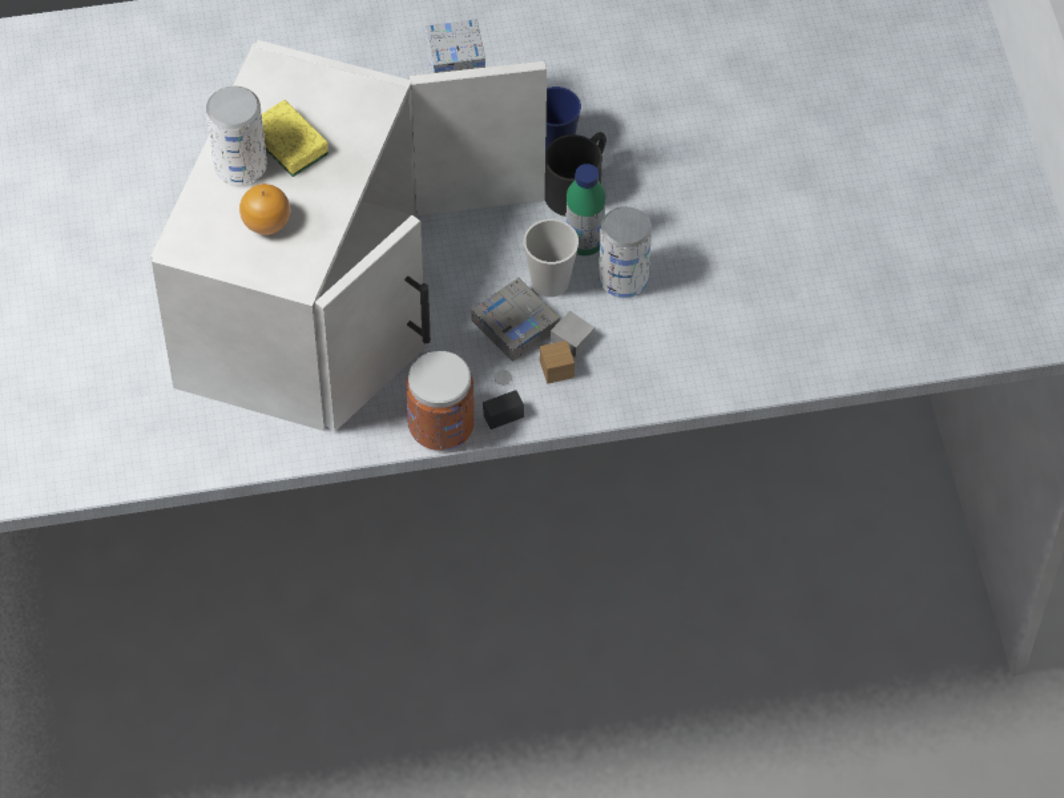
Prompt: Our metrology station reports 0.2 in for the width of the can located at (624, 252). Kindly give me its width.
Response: I think there's been a mix-up: it looks like 0.2 feet, not 0.2 in.

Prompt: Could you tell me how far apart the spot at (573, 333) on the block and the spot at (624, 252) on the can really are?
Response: about 0.4 feet

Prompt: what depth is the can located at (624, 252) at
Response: about 12.7 feet

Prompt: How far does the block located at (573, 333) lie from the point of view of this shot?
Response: about 12.8 feet

